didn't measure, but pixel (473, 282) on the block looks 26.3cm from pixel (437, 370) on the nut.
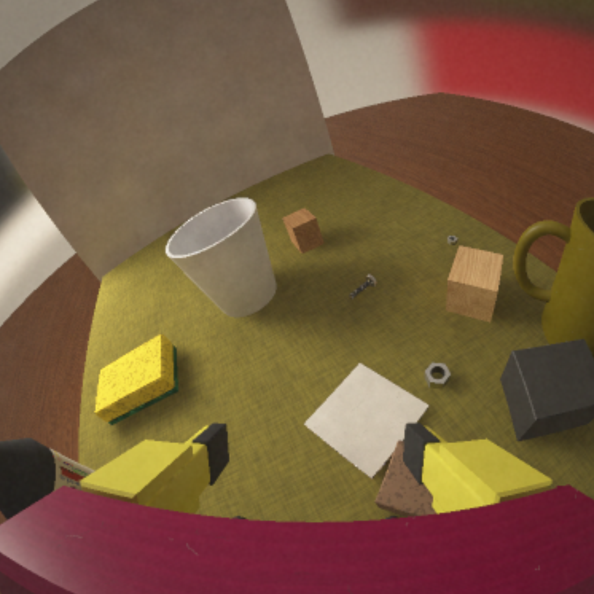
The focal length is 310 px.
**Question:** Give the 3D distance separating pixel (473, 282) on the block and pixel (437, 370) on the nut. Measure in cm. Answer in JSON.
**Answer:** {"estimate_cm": 7.2}

